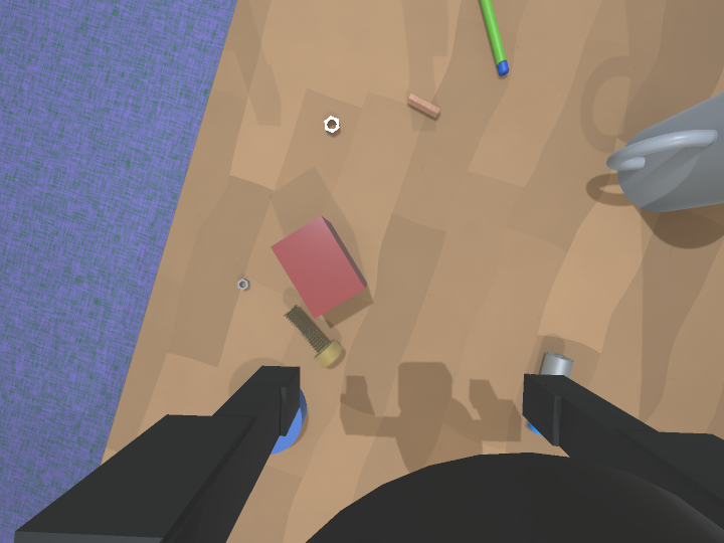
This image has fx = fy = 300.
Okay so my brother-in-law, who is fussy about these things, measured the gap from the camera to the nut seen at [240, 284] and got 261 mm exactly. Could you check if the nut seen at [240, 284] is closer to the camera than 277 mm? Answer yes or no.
yes

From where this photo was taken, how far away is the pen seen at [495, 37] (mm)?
The camera is 234 mm from the pen seen at [495, 37].

